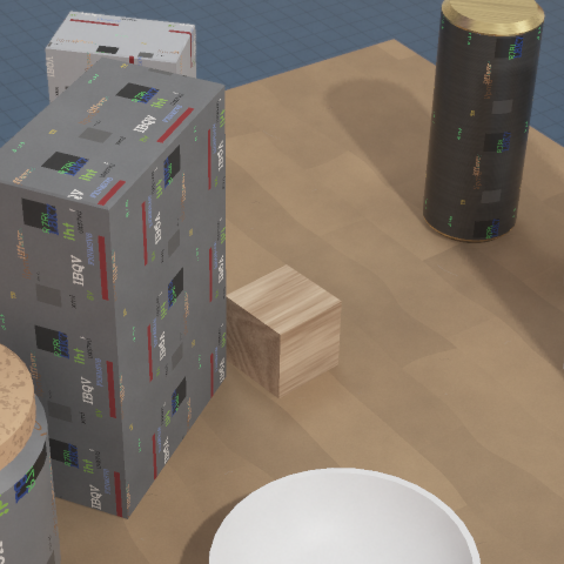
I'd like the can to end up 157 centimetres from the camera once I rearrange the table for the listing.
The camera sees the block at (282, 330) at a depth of 67 centimetres.
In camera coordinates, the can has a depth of 75 centimetres.
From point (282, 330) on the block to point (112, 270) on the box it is 14 centimetres.
